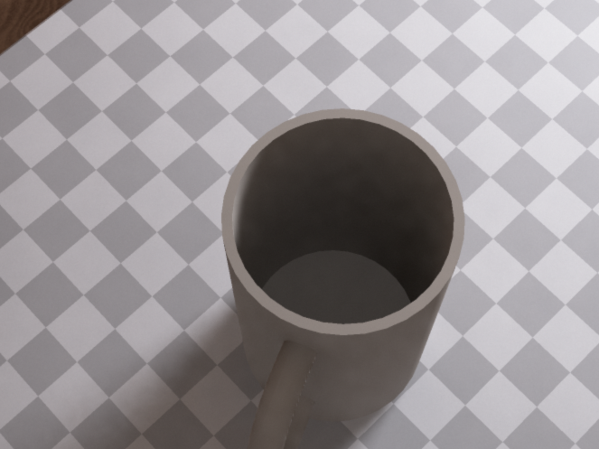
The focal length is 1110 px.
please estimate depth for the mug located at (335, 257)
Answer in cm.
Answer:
about 42cm
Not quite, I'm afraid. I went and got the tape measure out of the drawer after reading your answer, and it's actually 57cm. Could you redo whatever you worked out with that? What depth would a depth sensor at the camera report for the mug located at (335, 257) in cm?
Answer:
57cm
